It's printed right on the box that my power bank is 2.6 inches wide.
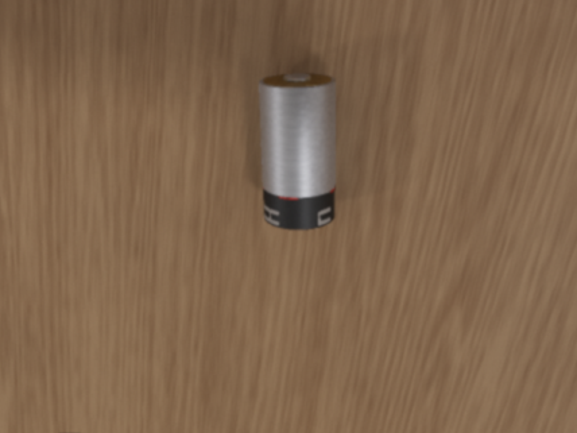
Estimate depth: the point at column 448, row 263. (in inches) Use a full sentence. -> In camera coordinates, the point at column 448, row 263 has a depth of 9.5 inches.
